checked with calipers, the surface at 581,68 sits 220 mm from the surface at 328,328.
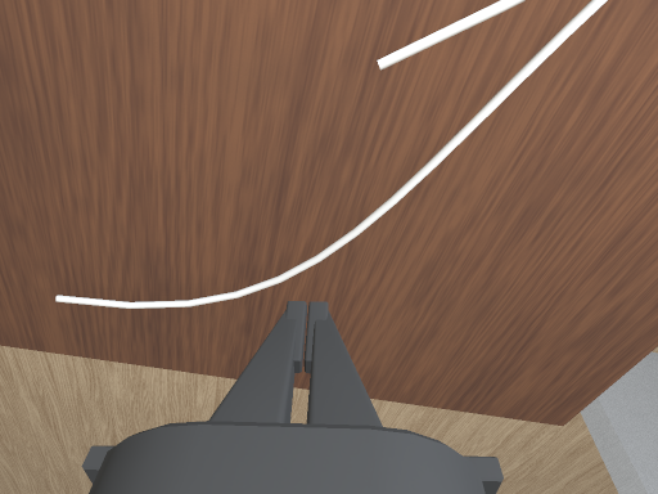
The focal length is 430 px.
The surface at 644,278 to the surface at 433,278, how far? Roughly 177 mm
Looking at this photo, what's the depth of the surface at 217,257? Roughly 352 mm
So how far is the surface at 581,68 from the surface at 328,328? 220 mm
